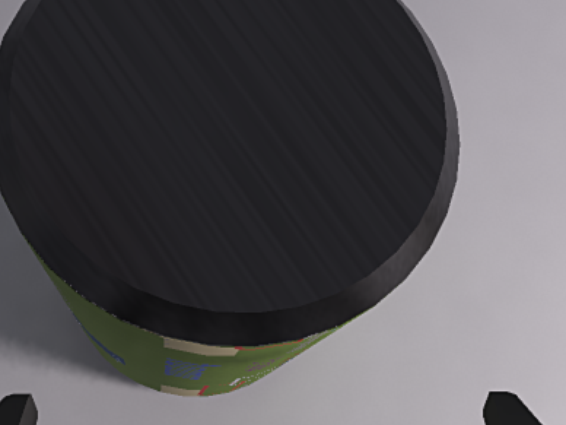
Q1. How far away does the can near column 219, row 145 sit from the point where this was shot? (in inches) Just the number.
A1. 3.8

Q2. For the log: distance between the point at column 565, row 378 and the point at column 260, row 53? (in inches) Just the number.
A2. 6.5

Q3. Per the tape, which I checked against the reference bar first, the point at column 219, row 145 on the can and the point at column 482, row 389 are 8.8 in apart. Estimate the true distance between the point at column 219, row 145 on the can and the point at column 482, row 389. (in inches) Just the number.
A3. 8.8

